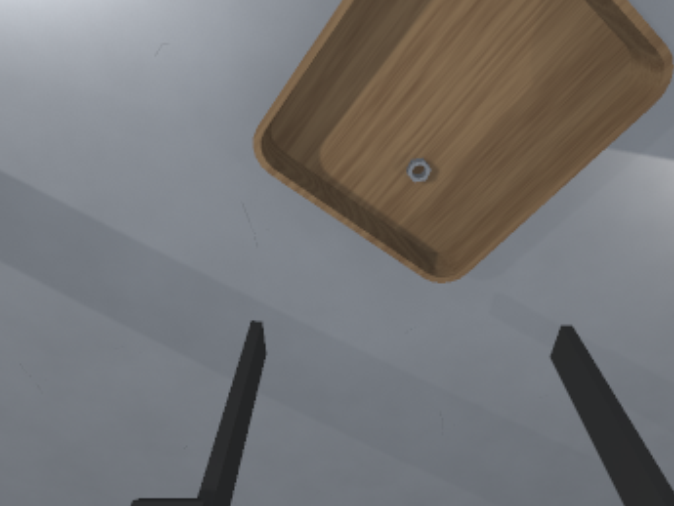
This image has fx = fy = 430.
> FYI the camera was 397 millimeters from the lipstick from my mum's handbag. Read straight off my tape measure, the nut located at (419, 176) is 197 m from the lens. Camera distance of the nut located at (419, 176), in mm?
I think there's been a mix-up: it looks like 197 millimeters, not 197 m.
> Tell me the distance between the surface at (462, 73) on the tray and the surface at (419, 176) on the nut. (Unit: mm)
~49 millimeters
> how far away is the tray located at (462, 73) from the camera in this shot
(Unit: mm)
~174 millimeters
